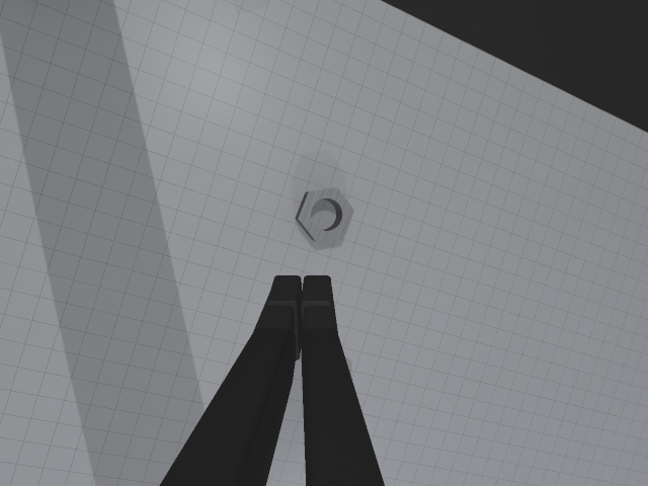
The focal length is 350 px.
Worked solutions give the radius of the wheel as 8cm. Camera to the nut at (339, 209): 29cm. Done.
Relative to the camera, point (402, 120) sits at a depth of 31cm.
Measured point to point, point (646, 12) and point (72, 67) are 211cm apart.
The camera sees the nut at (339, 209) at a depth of 29cm.
